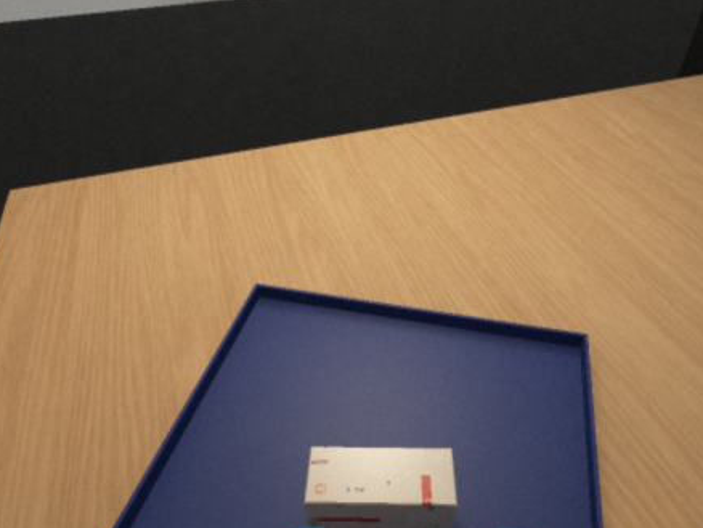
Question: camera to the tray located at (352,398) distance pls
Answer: approximately 0.365 m

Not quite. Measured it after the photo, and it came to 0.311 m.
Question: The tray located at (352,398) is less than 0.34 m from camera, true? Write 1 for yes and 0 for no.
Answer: 1

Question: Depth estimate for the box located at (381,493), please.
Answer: approximately 0.229 m

